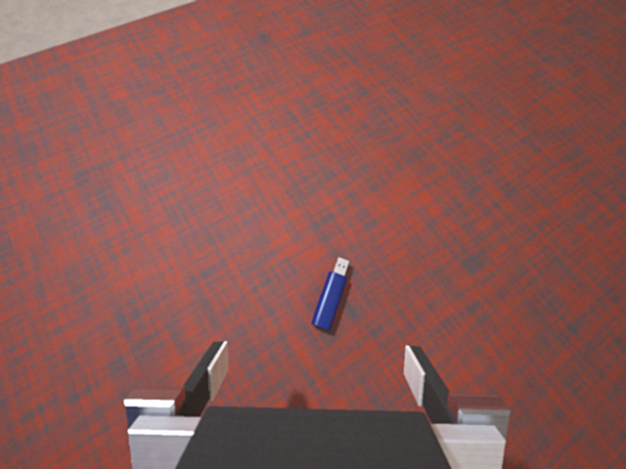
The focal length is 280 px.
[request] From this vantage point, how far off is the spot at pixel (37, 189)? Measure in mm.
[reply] 219
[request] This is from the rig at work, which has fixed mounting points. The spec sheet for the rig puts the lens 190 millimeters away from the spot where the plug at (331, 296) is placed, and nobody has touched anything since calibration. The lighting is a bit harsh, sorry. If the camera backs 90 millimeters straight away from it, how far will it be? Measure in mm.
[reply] 280
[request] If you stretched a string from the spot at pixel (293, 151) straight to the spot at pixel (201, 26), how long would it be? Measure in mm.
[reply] 183
